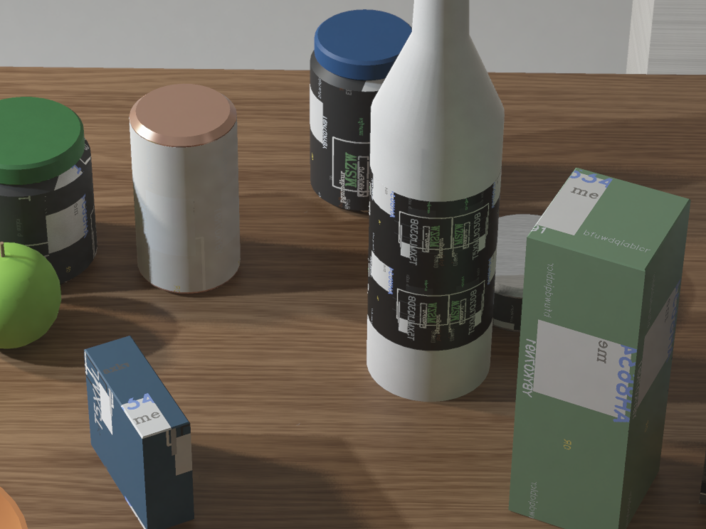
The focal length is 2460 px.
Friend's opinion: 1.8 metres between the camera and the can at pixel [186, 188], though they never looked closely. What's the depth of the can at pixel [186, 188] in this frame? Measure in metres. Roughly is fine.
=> 1.5
